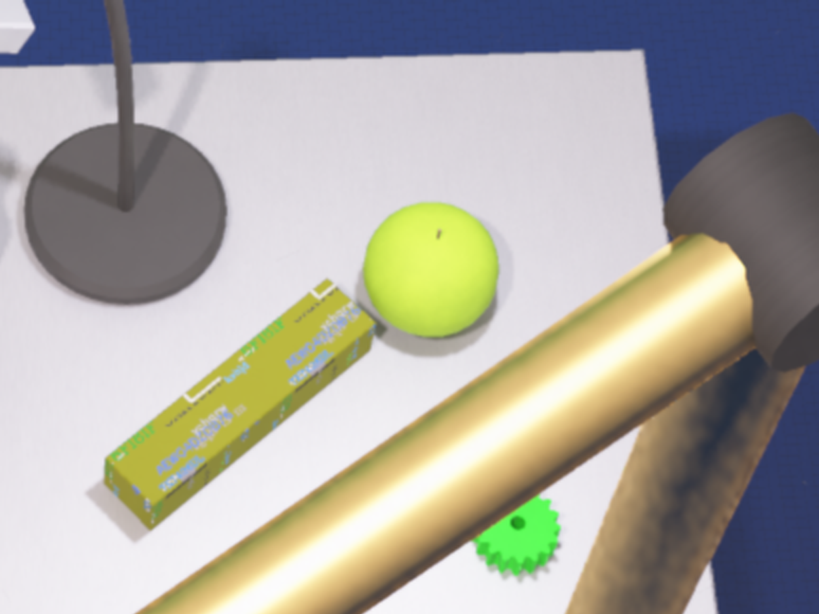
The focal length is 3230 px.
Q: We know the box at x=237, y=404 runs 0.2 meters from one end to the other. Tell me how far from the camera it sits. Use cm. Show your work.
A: Real size = 20.0 cm (from the question)
Opposite edges: (122, 499), (357, 305)
Apparent size = sqrt((357 - 122)**2 + (499 - 305)**2) = 305 px
Depth = focal length * real size / apparent size = 3230 * 20.0 / 305 = 211.8 cm
